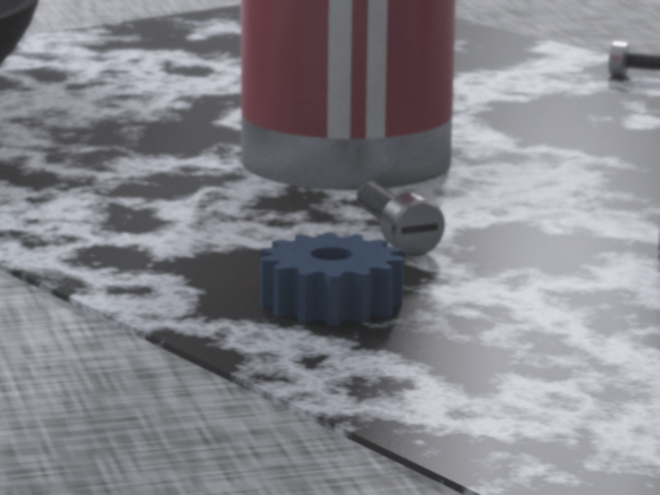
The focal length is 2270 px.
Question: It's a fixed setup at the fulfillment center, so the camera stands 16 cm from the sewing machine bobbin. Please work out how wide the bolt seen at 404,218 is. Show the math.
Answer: Distance ≈ 58.5 cm
Edges: (384, 238), (414, 192)
Size in the image = √((414 − 384)² + (238 − 192)²) = 55 px
Real size = distance × size in the image ÷ focal length = 58.5 × 55 ÷ 2270 = 1.4 cm
